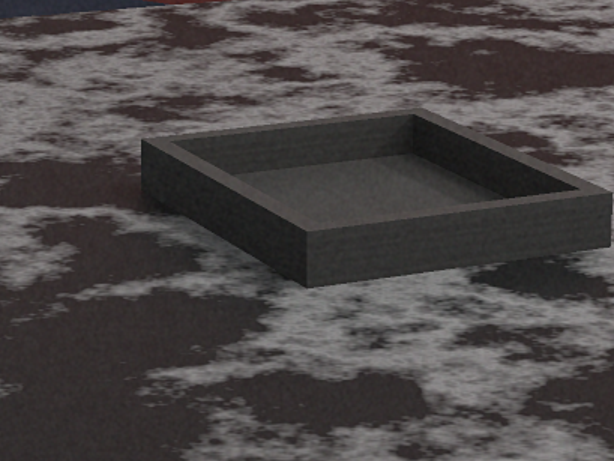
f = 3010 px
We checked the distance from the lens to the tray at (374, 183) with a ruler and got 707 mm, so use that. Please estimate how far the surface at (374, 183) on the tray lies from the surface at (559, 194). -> 60 mm
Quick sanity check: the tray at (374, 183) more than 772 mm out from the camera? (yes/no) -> no
